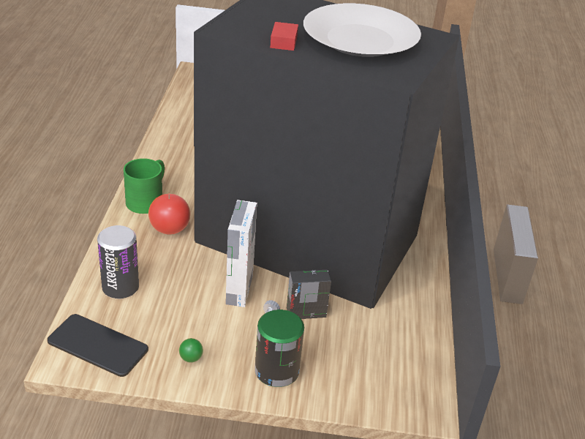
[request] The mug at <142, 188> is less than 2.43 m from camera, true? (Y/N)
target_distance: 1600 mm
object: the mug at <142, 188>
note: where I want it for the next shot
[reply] Y
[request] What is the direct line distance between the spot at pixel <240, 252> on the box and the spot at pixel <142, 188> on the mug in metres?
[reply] 0.33 m
